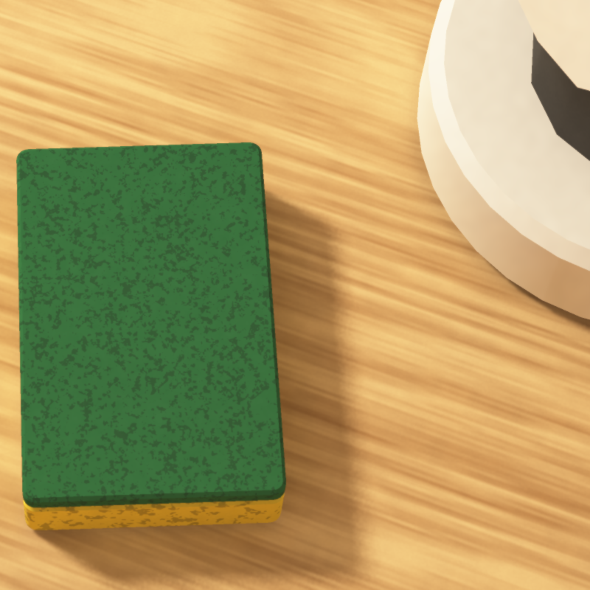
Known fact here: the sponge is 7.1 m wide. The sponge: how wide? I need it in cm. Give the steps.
7.1 m can't be right, so I'll go by the picture.
Depth ≈ 61.8 cm
Edges: (19, 340), (275, 332)
Apparent span = sqrt((275 - 19)^2 + (340 - 332)^2) = 256 px
Focal length ≈ 2220 px
Physical span = depth * apparent span / focal length = 61.8 * 256 / 2220 = 7.1 cm
